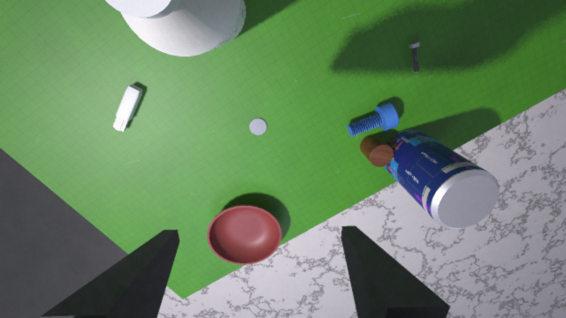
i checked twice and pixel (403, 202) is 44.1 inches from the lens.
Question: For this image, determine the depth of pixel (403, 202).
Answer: It's 44.1 inches.

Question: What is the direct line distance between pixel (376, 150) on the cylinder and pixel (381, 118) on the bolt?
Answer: Straight line: 1.2 inches.

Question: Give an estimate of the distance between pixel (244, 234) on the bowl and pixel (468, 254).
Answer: Straight line: 52.5 inches.

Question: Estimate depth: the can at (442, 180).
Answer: 8.6 inches.

